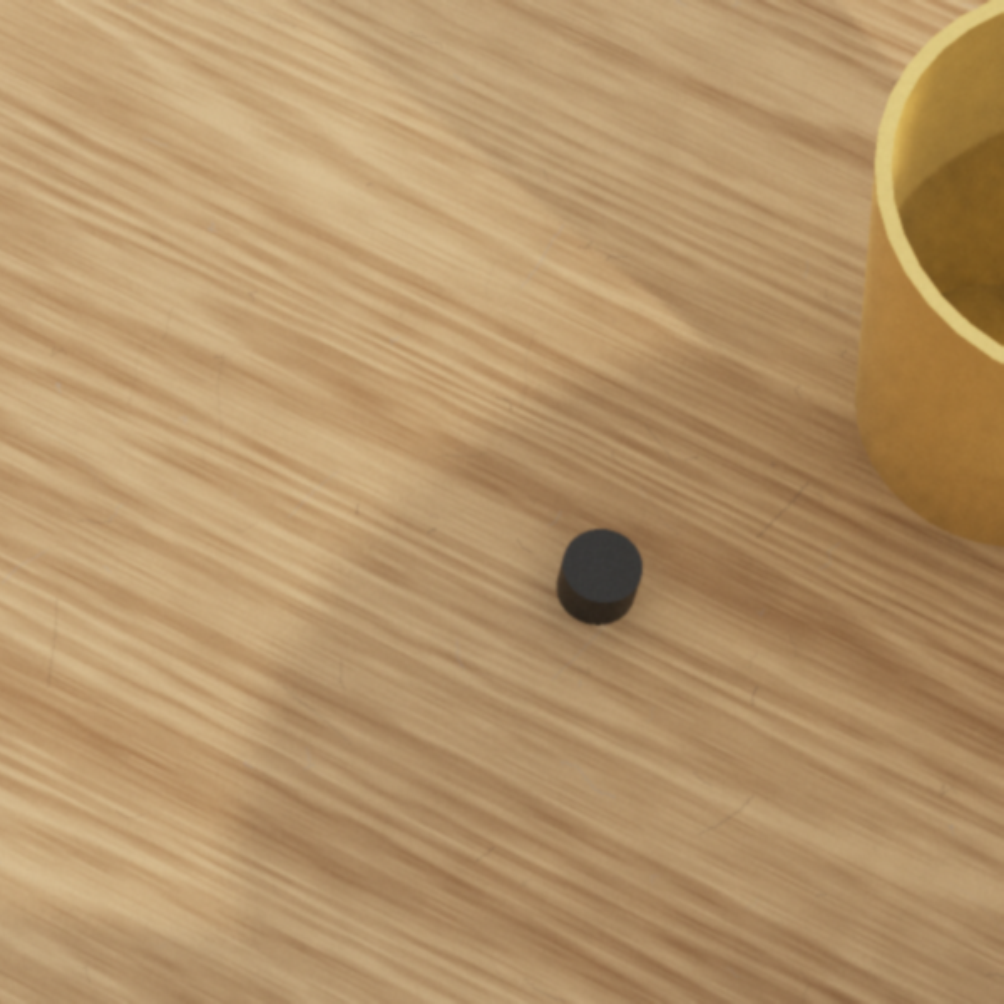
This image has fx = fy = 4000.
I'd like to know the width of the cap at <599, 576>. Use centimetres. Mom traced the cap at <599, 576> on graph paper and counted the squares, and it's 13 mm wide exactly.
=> 1.3 cm
